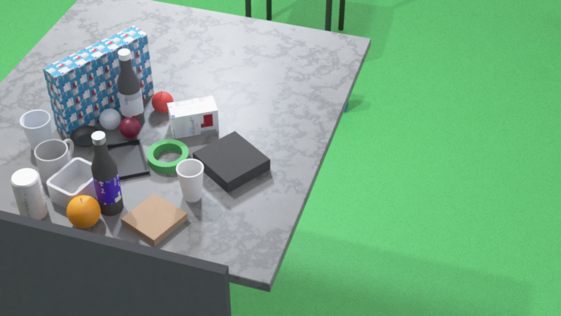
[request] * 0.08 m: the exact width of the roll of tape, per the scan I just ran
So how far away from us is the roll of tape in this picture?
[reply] 1.69 m
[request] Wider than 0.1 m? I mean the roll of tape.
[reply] no
